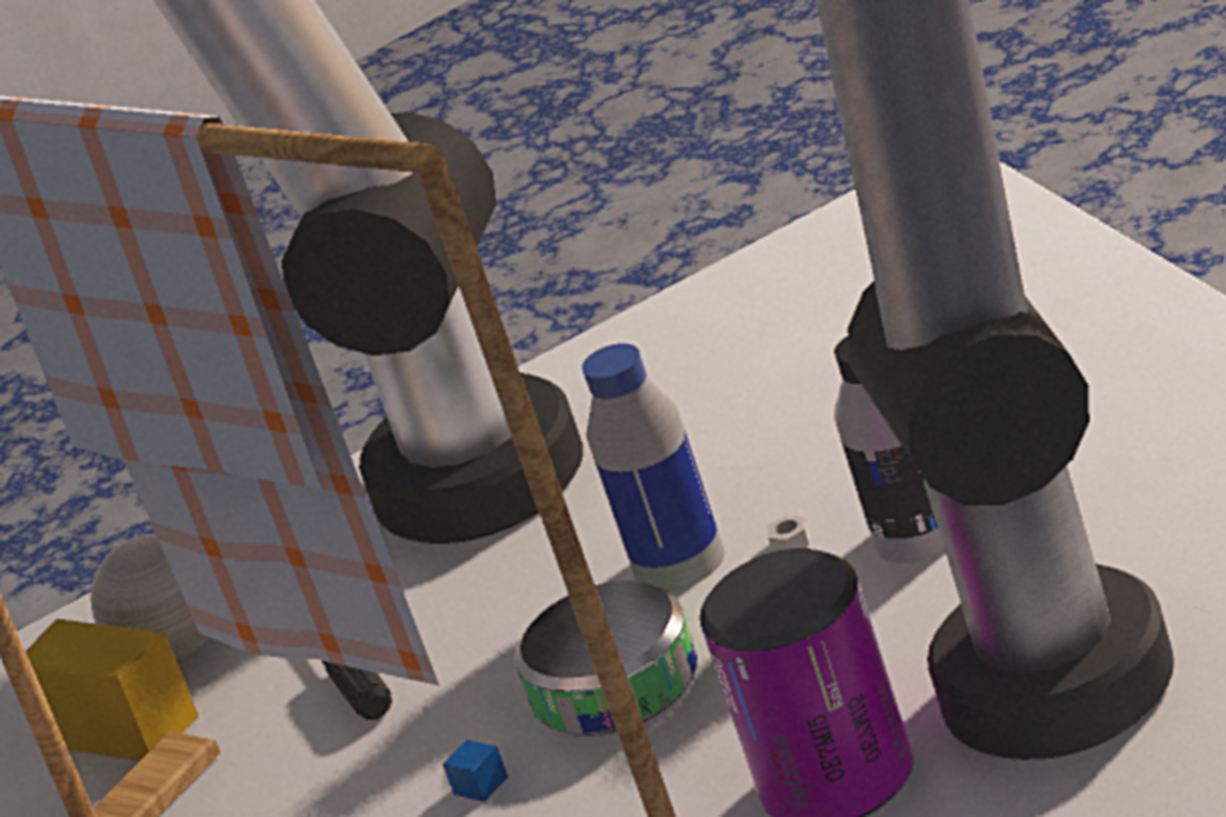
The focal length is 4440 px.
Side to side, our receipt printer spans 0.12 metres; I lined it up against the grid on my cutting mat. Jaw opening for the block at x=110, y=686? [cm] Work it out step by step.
Depth ≈ 221.0 cm
Endpoints: (52, 709), (173, 657)
Apparent span = sqrt((173 - 52)^2 + (709 - 657)^2) = 132 px
True span = depth * apparent span / focal length = 221.0 * 132 / 4440 = 6.6 cm
